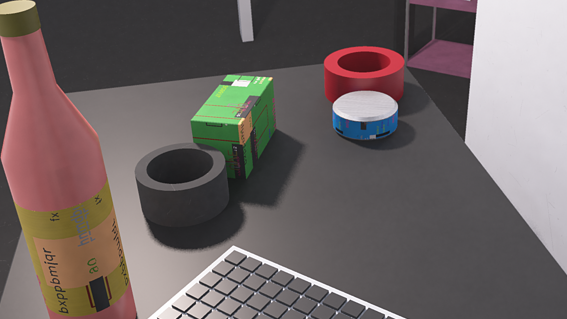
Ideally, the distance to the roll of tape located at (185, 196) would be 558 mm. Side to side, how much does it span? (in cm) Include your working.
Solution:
Depth ≈ 75.8 cm
Opposite edges: (138, 192), (227, 177)
Apparent size = √((227 - 138)² + (192 - 177)²) = 90 px
Focal length ≈ 690 px
Real size = depth × apparent size / focal length = 75.8 × 90 / 690 = 9.9 cm
